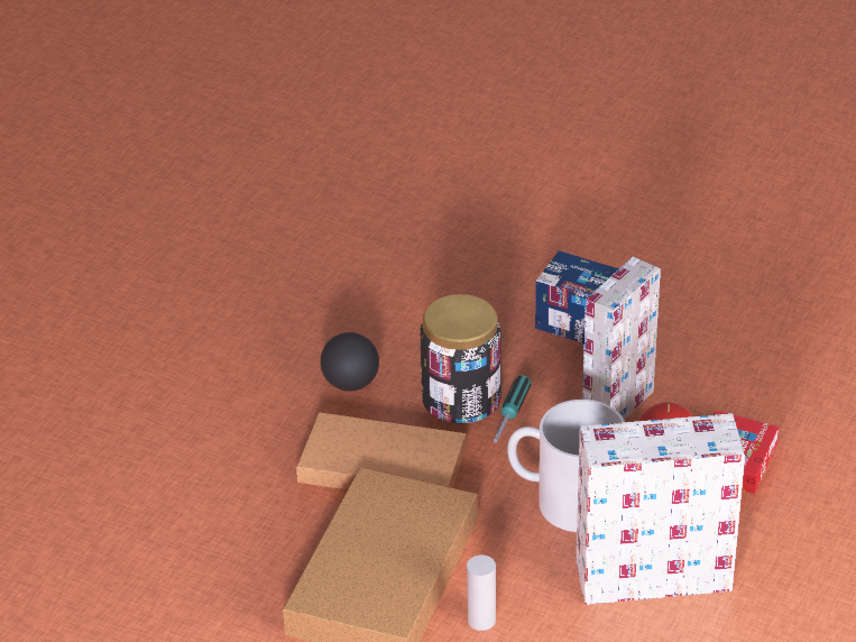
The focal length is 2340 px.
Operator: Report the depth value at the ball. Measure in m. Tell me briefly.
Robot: Maybe 2.62 m.
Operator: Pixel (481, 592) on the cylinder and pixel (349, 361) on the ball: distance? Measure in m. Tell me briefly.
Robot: Approximately 0.39 m.
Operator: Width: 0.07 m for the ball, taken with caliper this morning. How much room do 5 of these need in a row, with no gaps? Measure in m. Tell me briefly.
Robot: It works out to 0.35 m.
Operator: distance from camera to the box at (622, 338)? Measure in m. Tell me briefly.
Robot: 2.72 m from the camera.
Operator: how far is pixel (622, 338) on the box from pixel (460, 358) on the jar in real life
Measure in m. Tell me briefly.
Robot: I get 0.19 m.
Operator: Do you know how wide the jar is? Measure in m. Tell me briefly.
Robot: 0.09 m wide.
